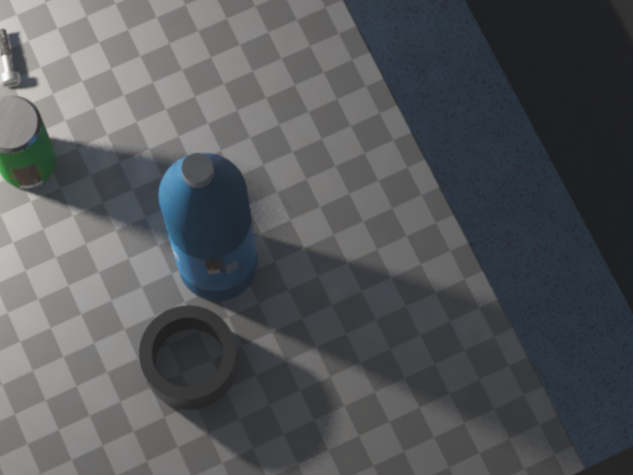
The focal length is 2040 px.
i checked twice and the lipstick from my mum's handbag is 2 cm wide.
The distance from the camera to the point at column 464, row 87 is 318 cm.
